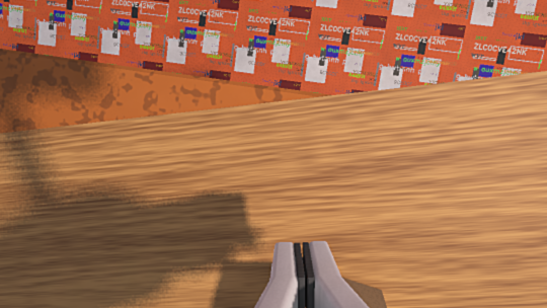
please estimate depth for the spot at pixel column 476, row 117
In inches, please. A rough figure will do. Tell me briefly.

8 in from the camera.

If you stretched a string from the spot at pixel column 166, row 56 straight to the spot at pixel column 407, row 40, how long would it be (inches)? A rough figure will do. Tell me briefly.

Around 27 in, point to point.

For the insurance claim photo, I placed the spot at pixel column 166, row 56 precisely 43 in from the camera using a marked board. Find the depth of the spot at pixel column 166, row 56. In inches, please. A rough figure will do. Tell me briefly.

Depth: 43 in.

